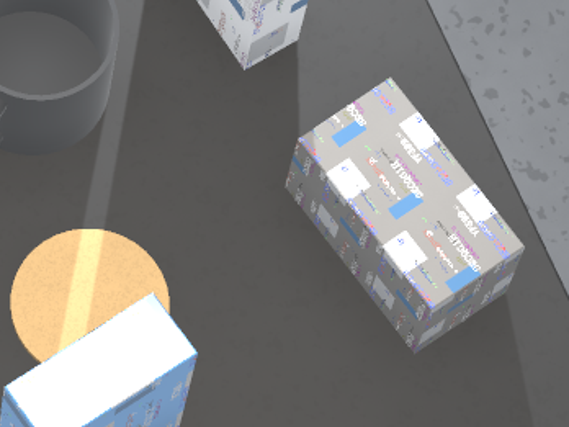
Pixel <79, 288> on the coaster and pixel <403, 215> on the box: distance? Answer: 0.19 m
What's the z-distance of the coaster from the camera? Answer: 2.68 m
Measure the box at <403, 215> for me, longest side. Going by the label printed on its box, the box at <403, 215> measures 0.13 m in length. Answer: 0.13 m
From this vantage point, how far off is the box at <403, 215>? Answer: 2.55 m
